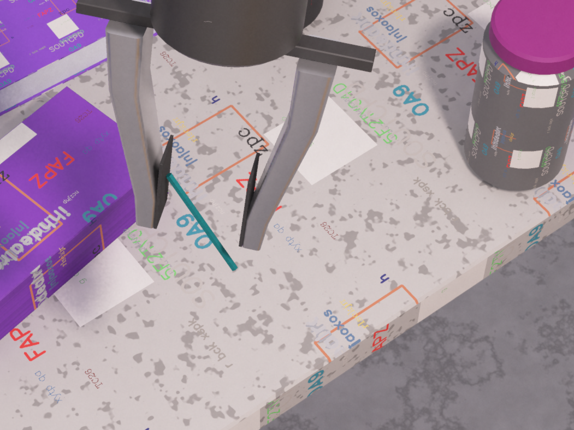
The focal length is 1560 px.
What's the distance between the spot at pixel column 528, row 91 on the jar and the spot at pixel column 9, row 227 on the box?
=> 32.5 cm.
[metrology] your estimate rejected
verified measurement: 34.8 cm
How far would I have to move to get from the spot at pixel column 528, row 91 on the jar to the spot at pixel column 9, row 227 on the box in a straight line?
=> 34.8 cm.
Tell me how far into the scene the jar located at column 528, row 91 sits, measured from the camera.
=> 100.3 cm.
